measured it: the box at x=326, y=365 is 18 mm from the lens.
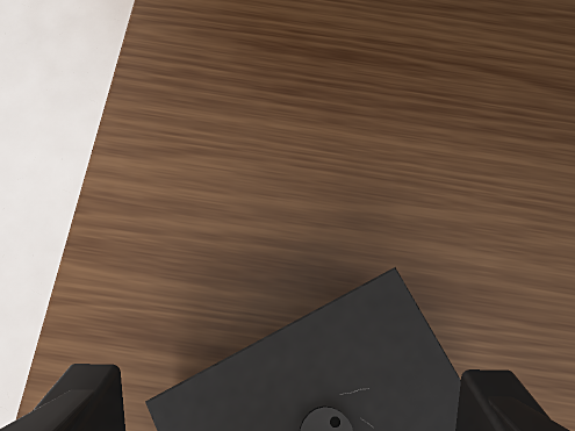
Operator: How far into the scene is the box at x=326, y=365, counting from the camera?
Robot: About 18 centimetres, going by the photo. Is 18 mm a typo?
